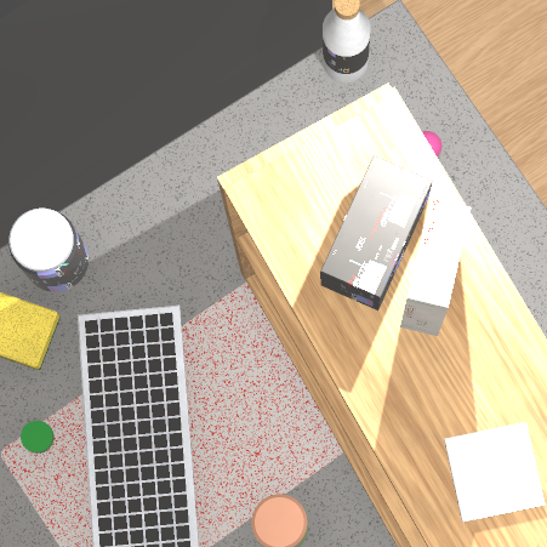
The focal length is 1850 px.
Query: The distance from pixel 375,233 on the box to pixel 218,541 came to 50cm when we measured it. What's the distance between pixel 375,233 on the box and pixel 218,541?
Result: 50cm
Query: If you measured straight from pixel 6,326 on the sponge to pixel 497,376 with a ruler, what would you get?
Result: 56cm
